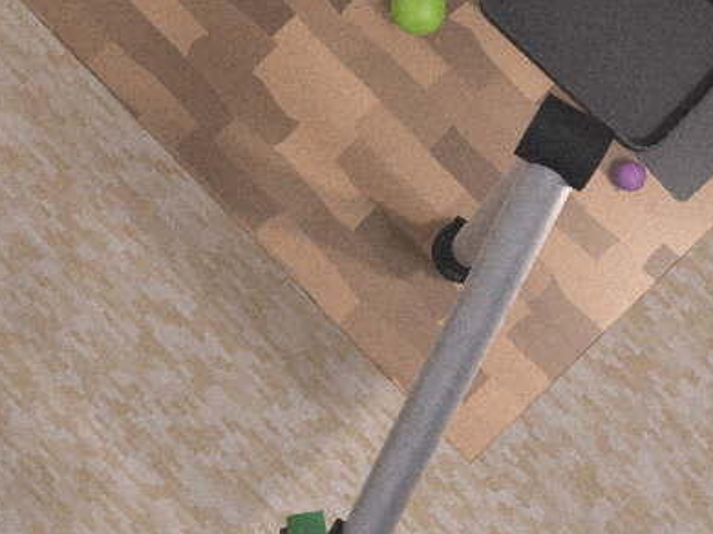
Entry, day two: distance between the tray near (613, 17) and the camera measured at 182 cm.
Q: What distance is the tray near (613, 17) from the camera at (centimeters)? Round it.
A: 182
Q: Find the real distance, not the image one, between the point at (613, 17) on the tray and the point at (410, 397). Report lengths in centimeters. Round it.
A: 67
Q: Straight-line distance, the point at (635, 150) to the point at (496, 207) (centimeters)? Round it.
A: 43
